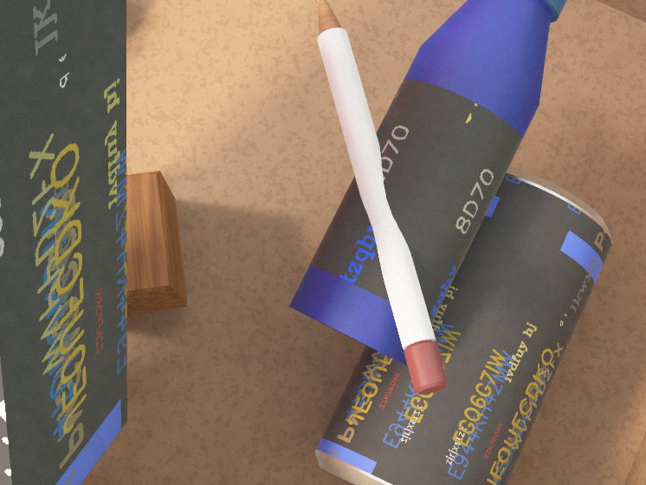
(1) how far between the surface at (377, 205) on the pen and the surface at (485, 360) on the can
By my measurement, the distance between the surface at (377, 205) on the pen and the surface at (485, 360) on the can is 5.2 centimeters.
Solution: 5.2 centimeters.
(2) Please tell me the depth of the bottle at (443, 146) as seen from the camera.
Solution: 27.4 centimeters.
